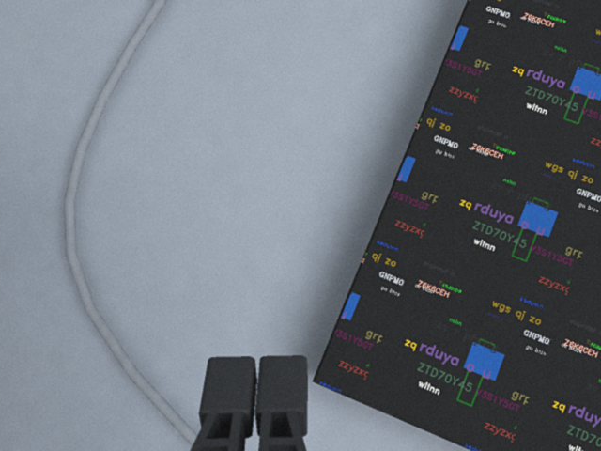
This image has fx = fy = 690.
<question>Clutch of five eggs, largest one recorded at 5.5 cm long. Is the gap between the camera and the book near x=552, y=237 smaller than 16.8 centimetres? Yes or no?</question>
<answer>No.</answer>
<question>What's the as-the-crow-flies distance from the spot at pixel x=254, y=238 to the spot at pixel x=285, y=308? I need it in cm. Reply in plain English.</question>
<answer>Roughly 3 centimetres.</answer>
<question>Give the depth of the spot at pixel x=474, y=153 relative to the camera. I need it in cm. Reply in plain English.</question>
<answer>Around 24.7 centimetres.</answer>
